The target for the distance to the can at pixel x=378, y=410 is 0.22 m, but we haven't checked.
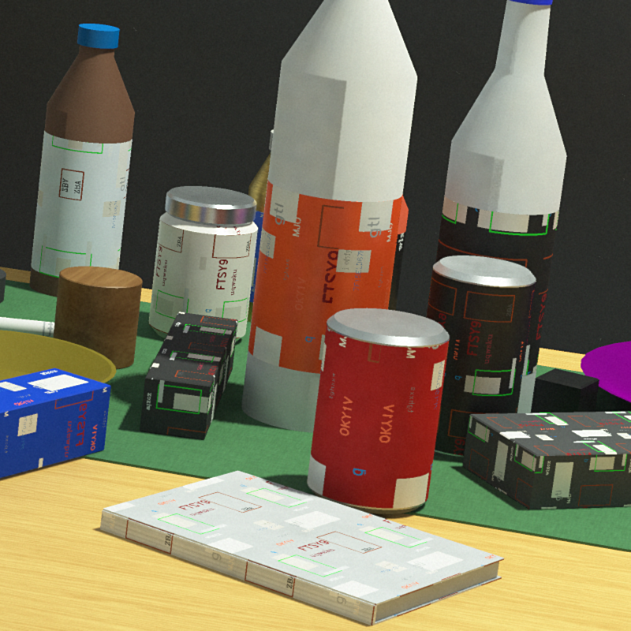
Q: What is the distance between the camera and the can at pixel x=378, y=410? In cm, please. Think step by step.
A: Real size ≈ 7.2 cm
Edge pixels: (317, 403), (437, 418)
Size in the image = √((437 − 317)² + (418 − 403)²) = 121 px
Focal length ≈ 3080 px
Depth = focal length × real size / size in the image = 3080 × 7.2 / 121 = 183.3 cm
